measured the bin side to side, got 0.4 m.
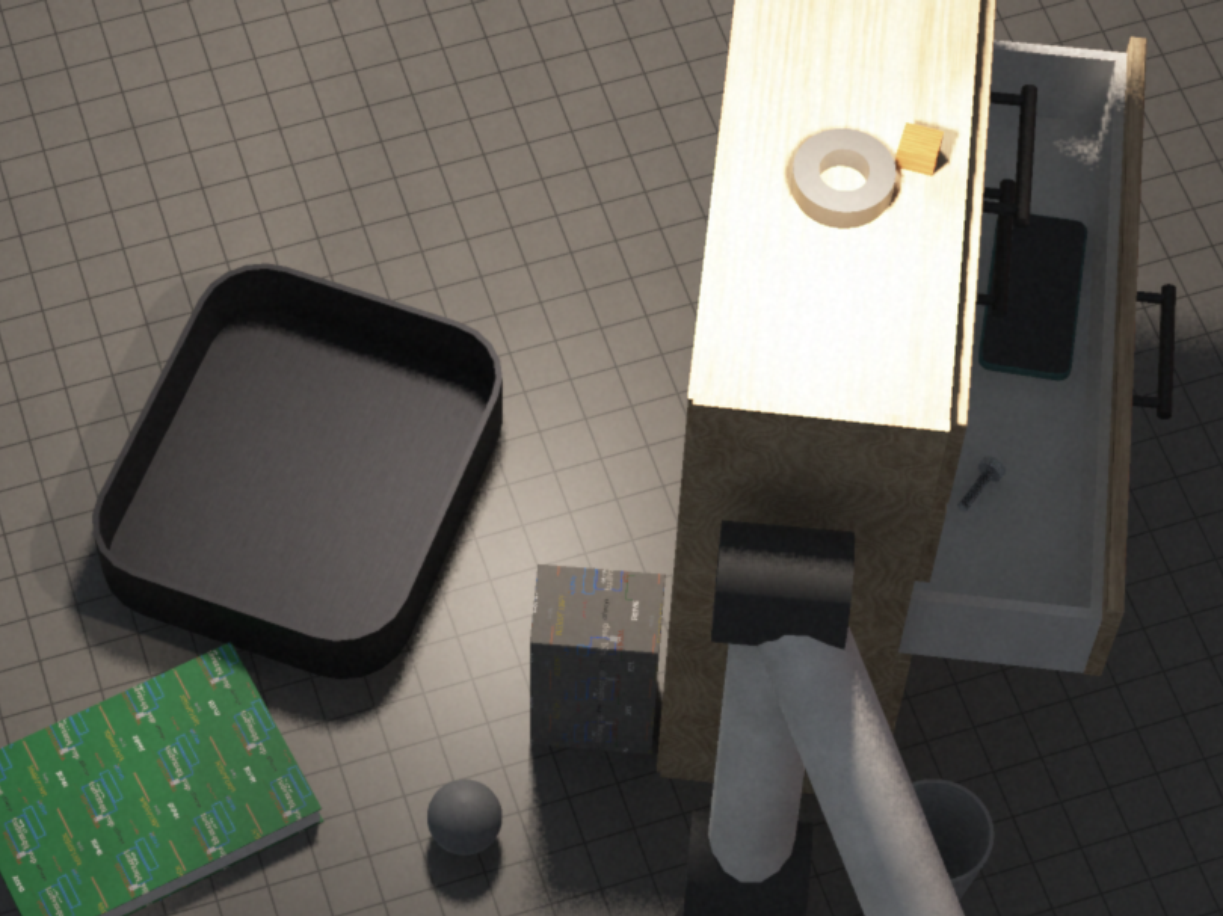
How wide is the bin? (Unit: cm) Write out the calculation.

Actual size ≈ 40.0 cm, as given
No estimate is needed, so the answer is 40.0 cm.
